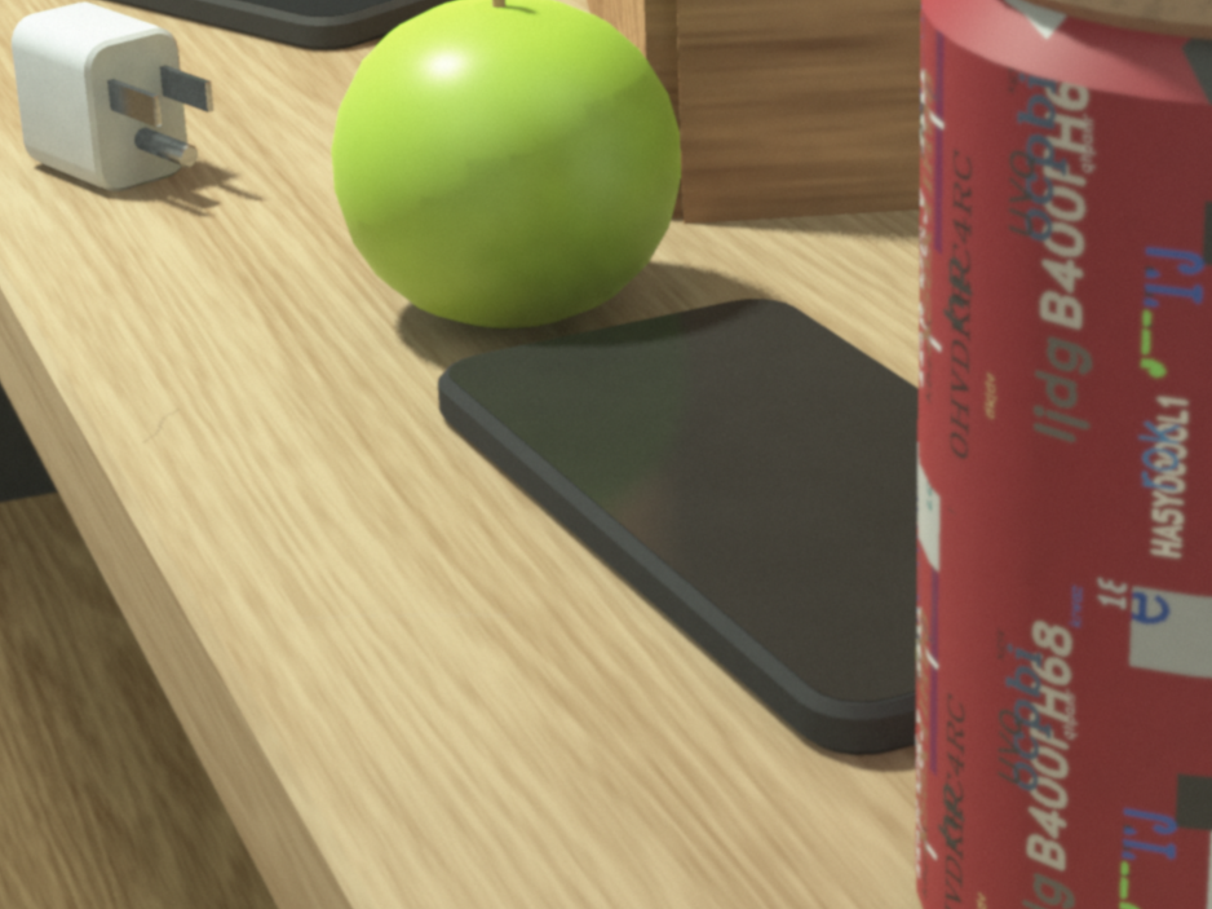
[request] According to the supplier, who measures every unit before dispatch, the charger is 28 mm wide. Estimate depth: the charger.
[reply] The camera is 472 mm from the charger.
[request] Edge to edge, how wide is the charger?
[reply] Based on your figure, 28 mm.
